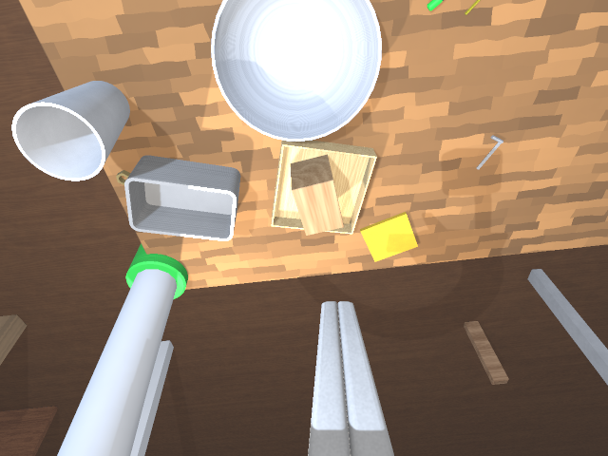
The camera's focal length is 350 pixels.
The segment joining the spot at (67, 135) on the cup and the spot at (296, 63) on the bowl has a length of 0.253 metres.
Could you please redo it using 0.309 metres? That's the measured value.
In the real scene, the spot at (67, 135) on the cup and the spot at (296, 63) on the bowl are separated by 0.309 metres, point to point.
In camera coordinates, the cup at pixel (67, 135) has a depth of 0.453 metres.
